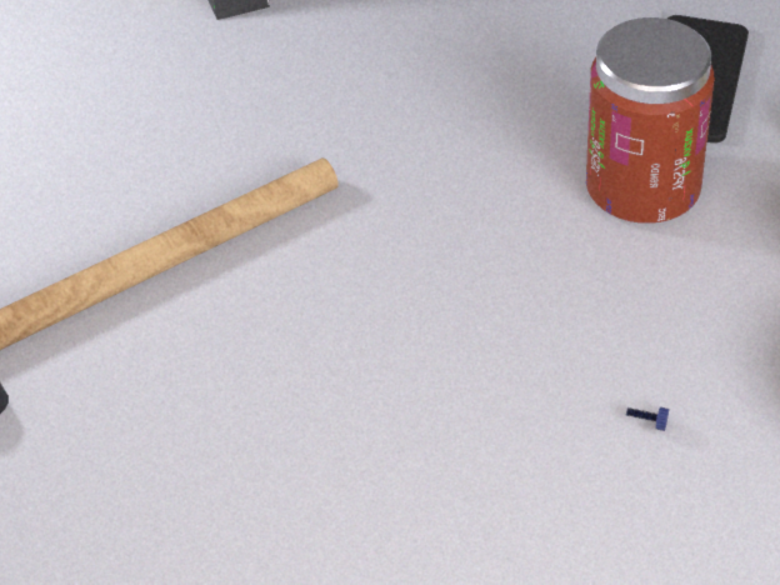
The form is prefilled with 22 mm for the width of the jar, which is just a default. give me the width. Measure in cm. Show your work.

Distance from the camera ≈ 107.2 cm
Edge pixels: (589, 117), (708, 123)
Size in pixels = √((708 − 589)² + (123 − 117)²) = 119 px
Focal length ≈ 1560 px
True size = distance from the camera × size in pixels / focal length = 107.2 × 119 / 1560 = 8.2 cm
